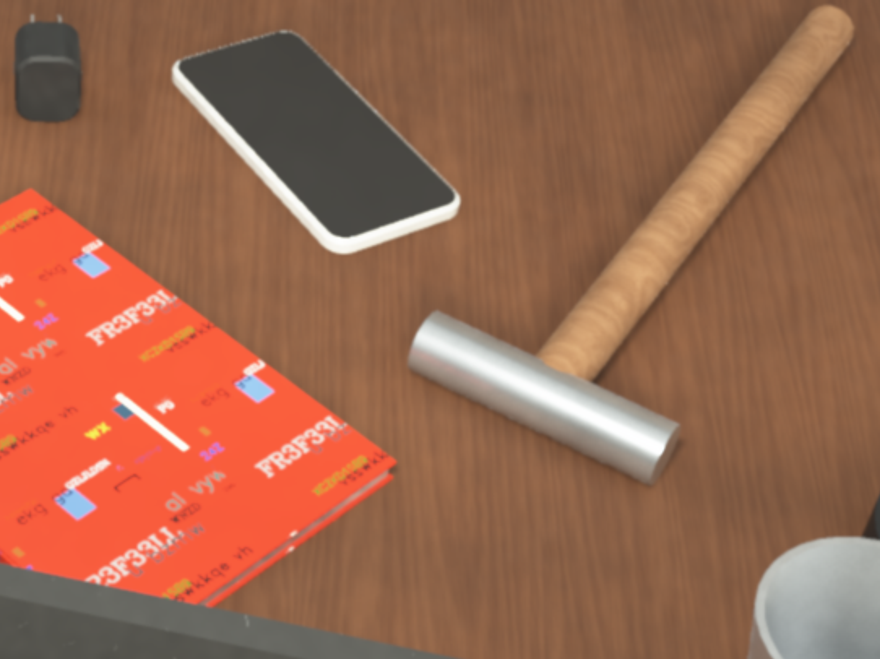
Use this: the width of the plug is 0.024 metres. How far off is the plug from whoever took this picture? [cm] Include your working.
Real size ≈ 2.4 cm (given)
Edge pixels: (15, 68), (80, 68)
Size in pixels = 80 - 15 = 65 px
Focal length ≈ 2220 px
Distance = focal length * real size / size in pixels = 2220 * 2.4 / 65 = 82.0 cm
